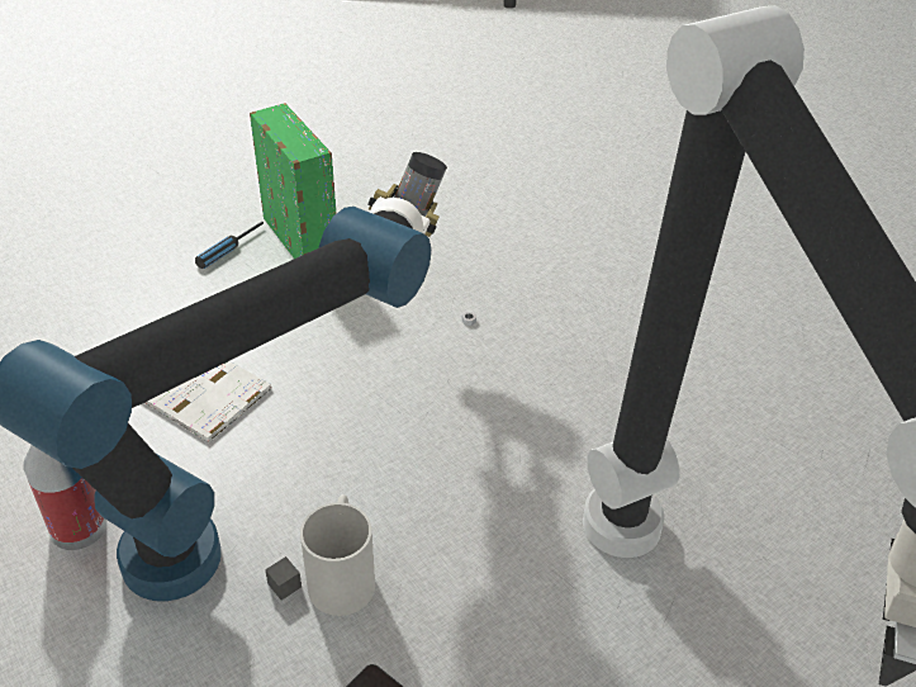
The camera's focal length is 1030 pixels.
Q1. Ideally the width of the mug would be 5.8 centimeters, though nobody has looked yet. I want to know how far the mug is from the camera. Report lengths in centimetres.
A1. 119.2cm

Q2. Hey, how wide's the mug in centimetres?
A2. 7.4cm

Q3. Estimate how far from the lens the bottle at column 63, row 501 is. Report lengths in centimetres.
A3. 117.6cm

